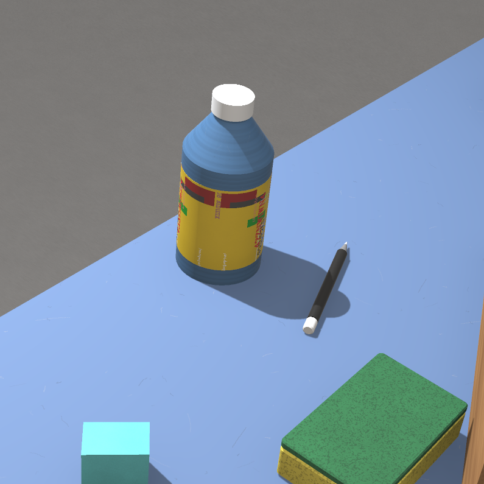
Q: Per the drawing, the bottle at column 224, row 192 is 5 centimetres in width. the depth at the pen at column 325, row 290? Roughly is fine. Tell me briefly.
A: 64 centimetres from the camera.
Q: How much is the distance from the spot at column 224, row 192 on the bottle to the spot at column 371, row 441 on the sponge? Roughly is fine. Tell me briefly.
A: 16 centimetres
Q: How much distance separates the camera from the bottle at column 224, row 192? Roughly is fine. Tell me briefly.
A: The depth is 60 centimetres.
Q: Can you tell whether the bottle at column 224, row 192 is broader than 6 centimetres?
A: No.
